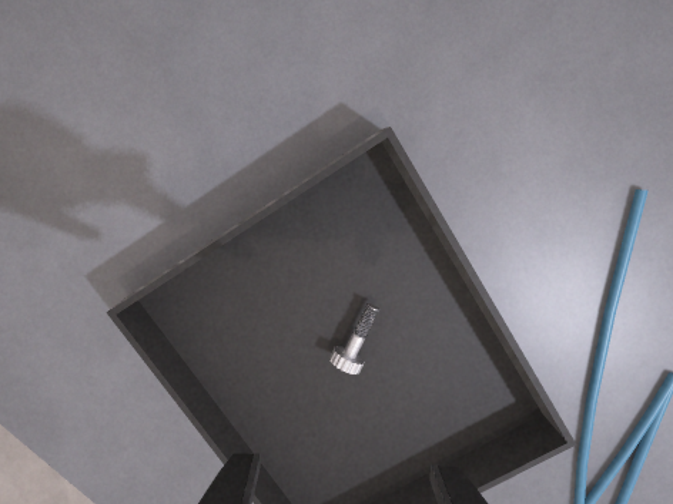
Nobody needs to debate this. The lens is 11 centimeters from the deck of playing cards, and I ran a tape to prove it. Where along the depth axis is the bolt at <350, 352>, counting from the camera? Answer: 27.3 centimeters.
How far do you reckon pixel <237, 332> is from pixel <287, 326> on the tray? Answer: 3 centimeters.
